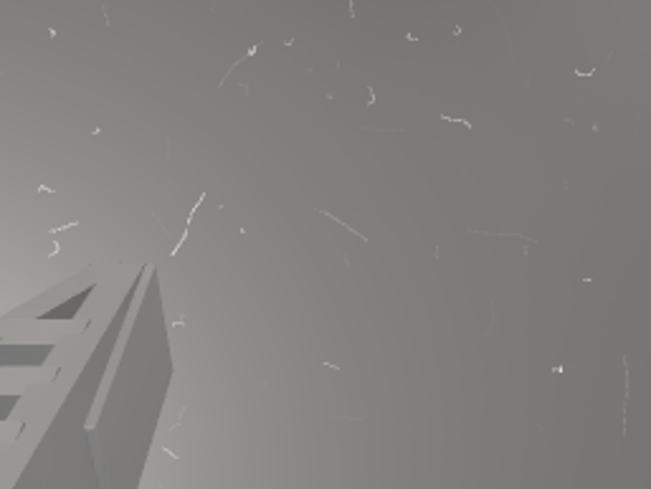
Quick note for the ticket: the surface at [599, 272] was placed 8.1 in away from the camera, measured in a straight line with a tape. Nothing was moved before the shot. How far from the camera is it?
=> Relative to the camera, the surface at [599, 272] sits at a depth of 8.1 in.
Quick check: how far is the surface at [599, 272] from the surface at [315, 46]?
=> Between the surface at [599, 272] and the surface at [315, 46], the distance is 2.8 in.
